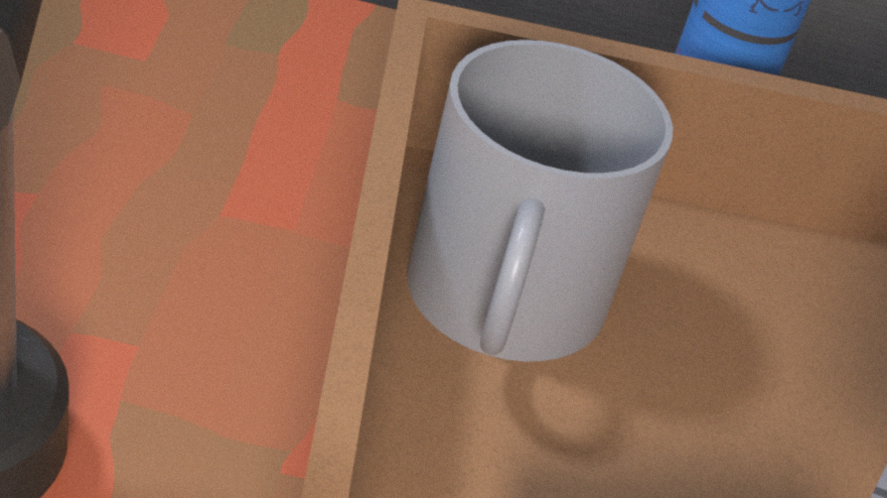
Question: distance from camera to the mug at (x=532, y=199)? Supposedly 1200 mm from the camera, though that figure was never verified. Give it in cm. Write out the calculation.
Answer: Real span: about 8.6 cm
Edge pixels: (429, 175), (639, 228)
Span in pixels = sqrt((639 - 429)^2 + (228 - 175)^2) = 217 px
Focal length: about 1400 px
Distance from the camera = focal length * real span / span in pixels = 1400 * 8.6 / 217 = 55.5 cm
